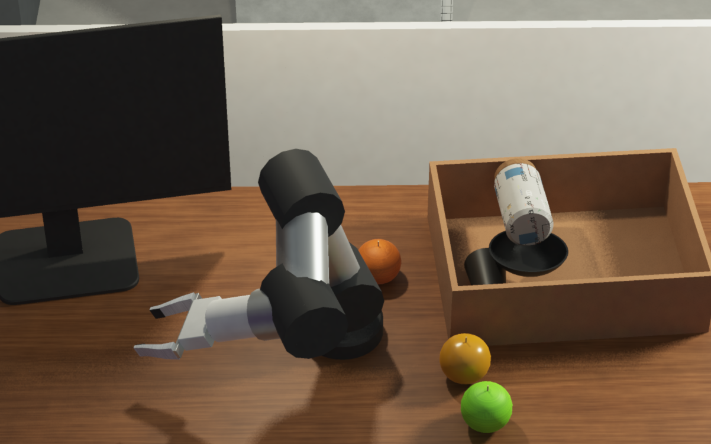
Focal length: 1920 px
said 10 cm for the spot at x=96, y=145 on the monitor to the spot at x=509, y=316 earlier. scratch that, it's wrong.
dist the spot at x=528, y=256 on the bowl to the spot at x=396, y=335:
25 cm.
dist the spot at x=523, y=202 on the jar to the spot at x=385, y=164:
59 cm.
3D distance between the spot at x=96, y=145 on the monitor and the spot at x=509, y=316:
68 cm.
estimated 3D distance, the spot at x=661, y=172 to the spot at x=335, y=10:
159 cm.
